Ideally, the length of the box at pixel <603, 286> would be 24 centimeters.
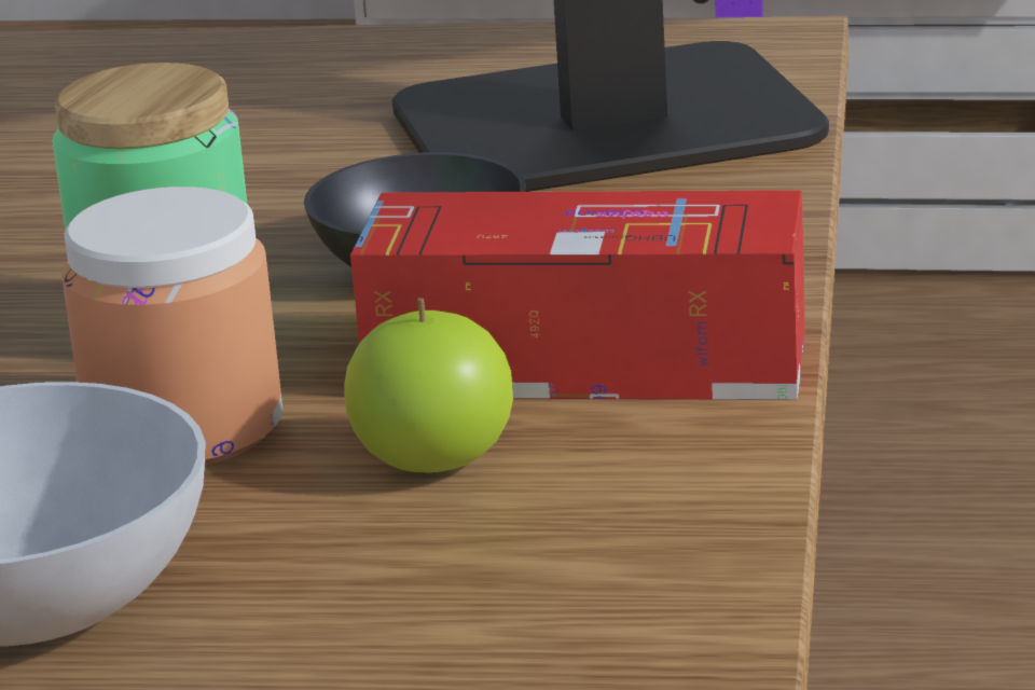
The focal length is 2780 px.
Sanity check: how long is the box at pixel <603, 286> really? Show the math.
Depth ≈ 123.7 cm
Opposite edges: (355, 297), (803, 294)
Apparent size = √((803 - 355)² + (297 - 294)²) = 448 px
Physical size = depth · apparent size / focal length = 123.7 · 448 / 2780 = 19.9 cm
